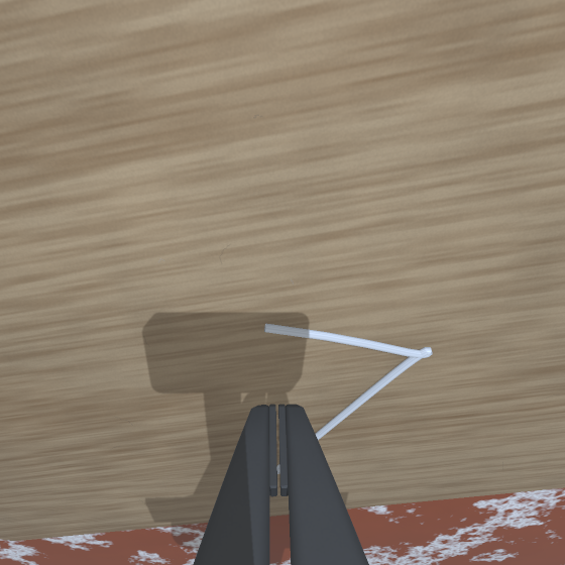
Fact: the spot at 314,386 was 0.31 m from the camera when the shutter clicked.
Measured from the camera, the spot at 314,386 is 0.31 m away.
